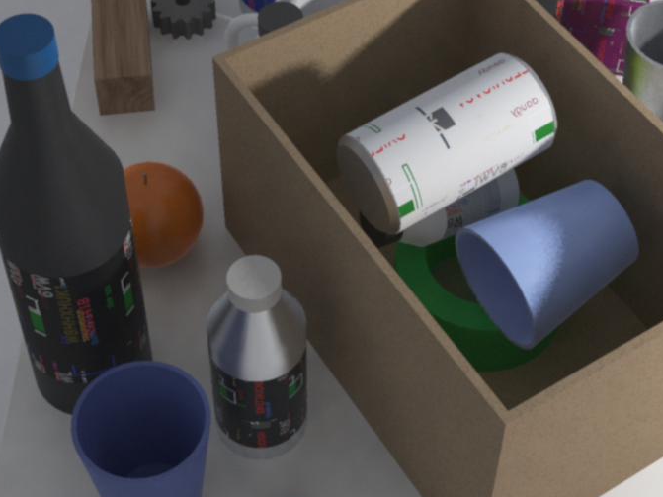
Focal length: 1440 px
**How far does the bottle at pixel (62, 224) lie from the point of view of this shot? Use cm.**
76.7 cm.

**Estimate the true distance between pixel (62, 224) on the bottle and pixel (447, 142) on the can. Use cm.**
22.6 cm.

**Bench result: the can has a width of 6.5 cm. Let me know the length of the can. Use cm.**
13.4 cm.

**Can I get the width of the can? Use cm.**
6.5 cm.

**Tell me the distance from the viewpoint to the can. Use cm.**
84.4 cm.

